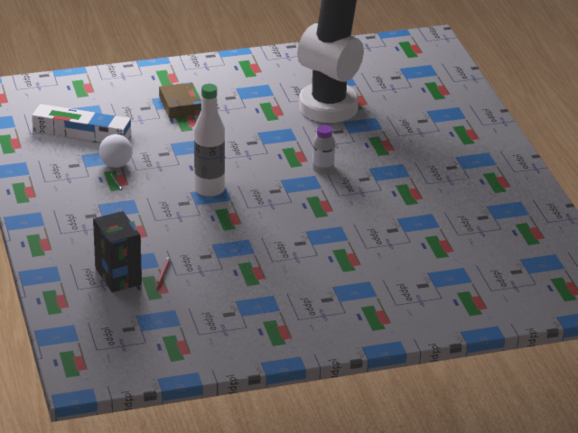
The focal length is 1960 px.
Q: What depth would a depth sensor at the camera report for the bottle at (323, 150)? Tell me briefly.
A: Maybe 3.9 meters.
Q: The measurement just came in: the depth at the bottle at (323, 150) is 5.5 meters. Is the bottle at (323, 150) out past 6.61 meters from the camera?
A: nope
